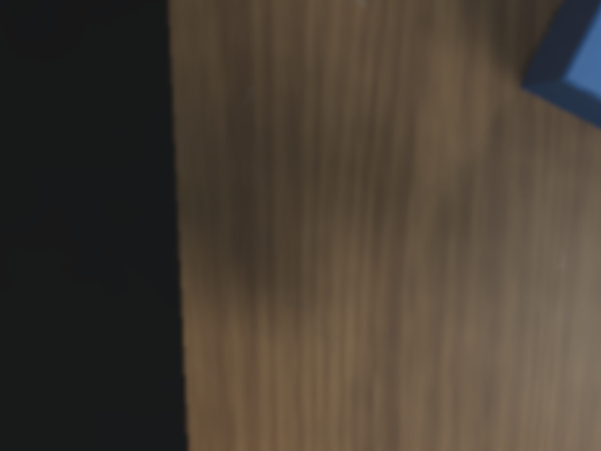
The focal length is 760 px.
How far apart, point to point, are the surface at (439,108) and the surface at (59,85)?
~563 millimeters
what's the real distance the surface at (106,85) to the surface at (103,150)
Estimated: 67 millimeters.
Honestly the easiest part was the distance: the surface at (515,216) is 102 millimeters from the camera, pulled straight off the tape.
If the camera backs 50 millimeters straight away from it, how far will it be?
That would be 152 millimeters.
